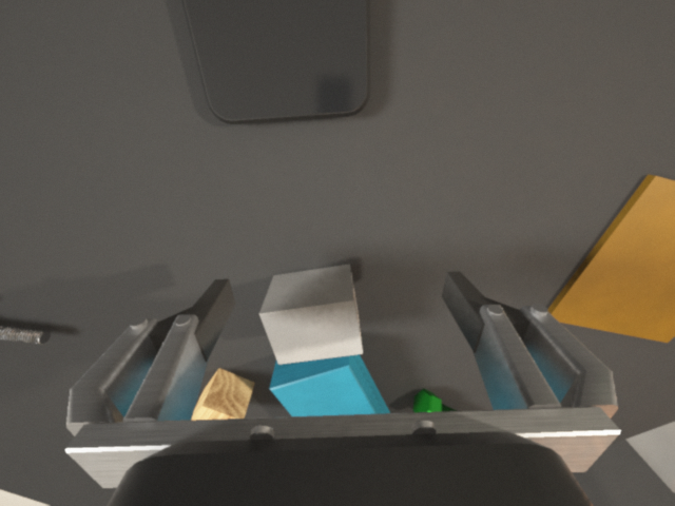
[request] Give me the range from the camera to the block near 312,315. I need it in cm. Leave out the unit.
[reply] 12.9
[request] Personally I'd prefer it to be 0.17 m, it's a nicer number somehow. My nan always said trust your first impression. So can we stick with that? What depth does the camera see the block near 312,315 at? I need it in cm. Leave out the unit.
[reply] 12.9
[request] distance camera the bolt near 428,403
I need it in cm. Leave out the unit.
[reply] 19.4
